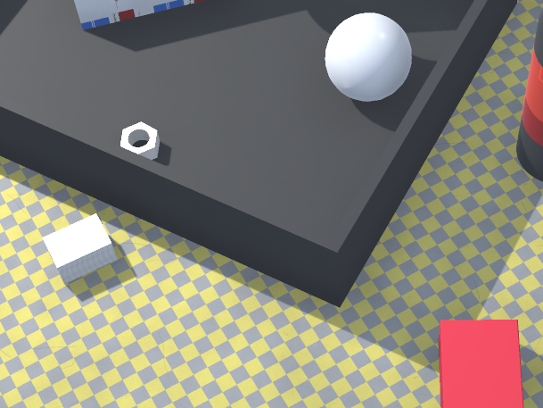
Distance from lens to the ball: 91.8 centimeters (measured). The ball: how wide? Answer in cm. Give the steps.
Distance ≈ 91.8 cm, as given
Endpoints: (337, 87), (399, 26)
Apparent span = √((399 - 337)² + (87 - 26)²) = 87 px
Focal length ≈ 1270 px
Physical span = distance · apparent span / focal length = 91.8 · 87 / 1270 = 6.3 cm
